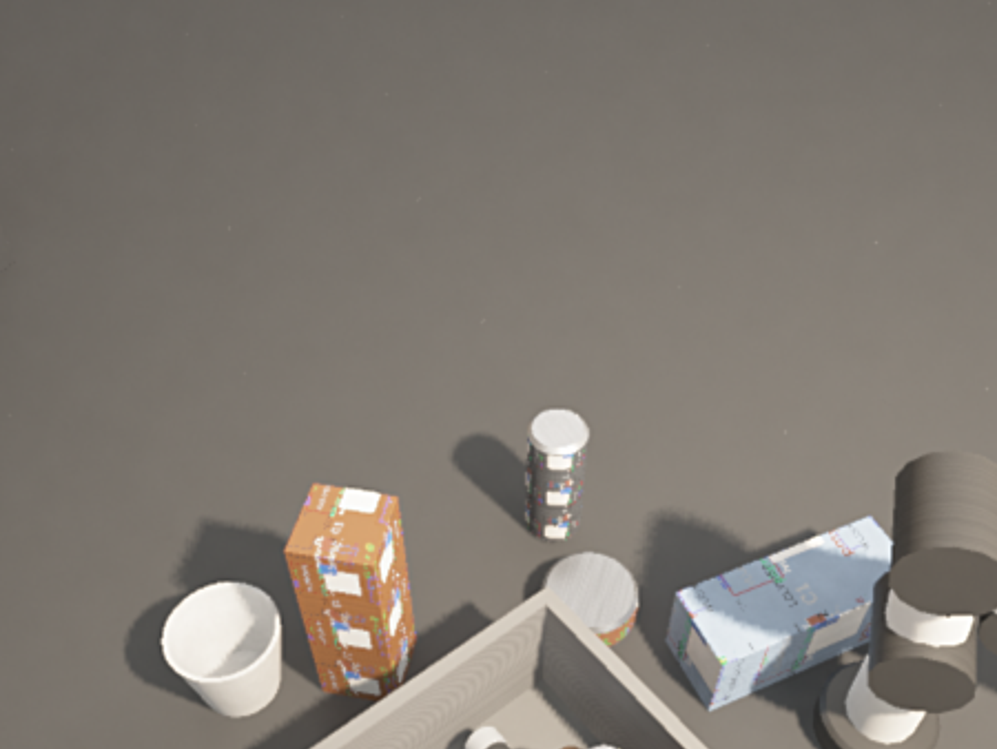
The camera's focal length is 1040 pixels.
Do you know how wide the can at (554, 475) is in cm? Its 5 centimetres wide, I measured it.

5 centimetres

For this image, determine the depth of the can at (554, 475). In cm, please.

93 centimetres

